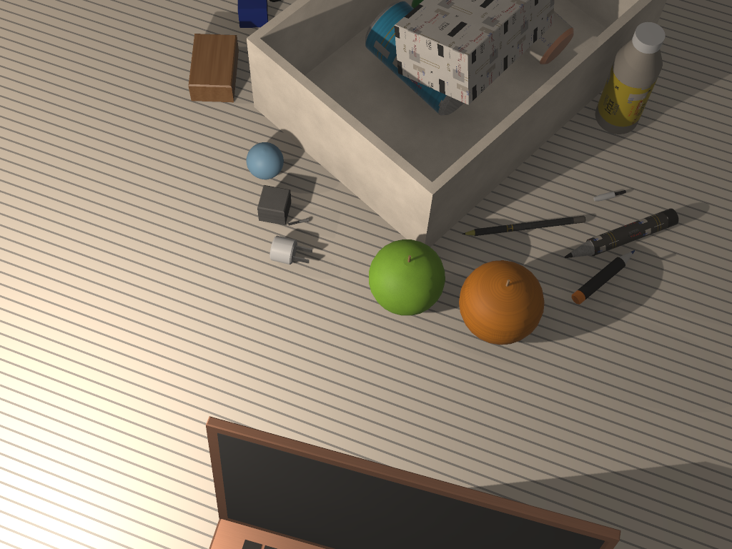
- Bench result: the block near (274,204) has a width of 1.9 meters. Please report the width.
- I think there's been a mix-up: it looks like 0.031 meters, not 1.9 meters.
